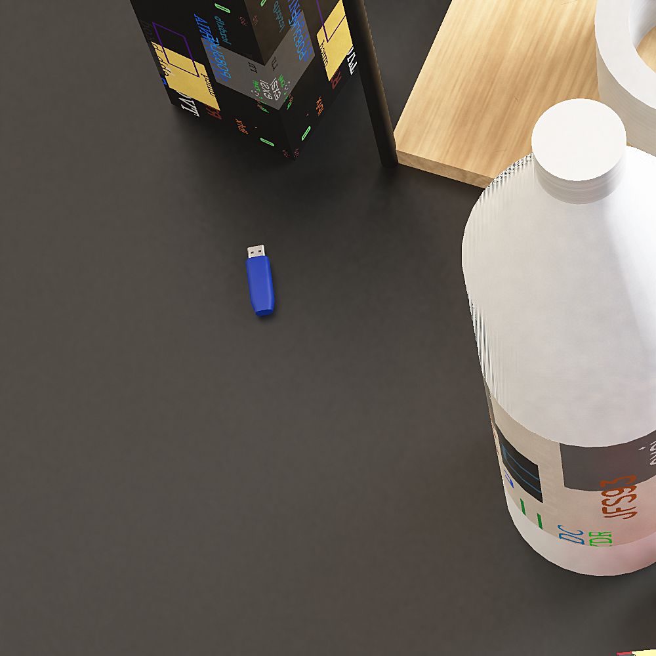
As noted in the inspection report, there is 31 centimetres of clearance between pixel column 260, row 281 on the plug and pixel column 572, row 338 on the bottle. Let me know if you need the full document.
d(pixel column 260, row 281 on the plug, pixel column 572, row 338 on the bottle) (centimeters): 31
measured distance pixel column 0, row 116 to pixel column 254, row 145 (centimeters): 13.3
